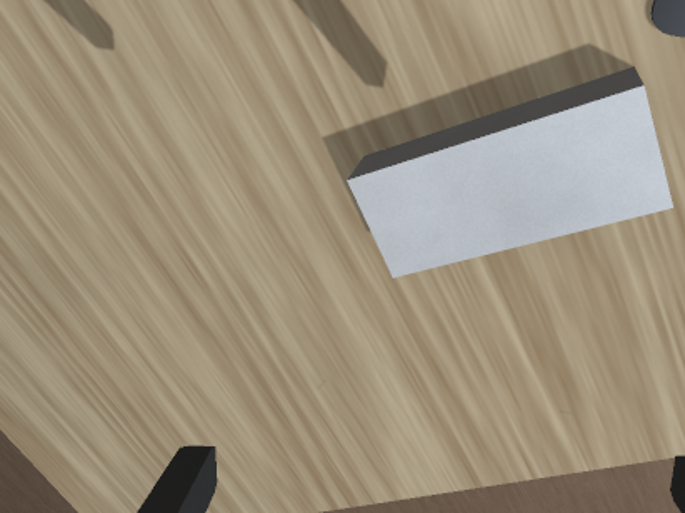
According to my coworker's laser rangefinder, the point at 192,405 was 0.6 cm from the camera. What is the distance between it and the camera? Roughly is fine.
0.6 cm can't be right. It looks like about 32 cm.

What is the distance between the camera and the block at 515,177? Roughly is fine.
Roughly 19 cm.

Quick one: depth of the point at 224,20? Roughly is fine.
21 cm, roughly.

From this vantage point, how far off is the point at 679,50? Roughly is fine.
That's 17 cm.

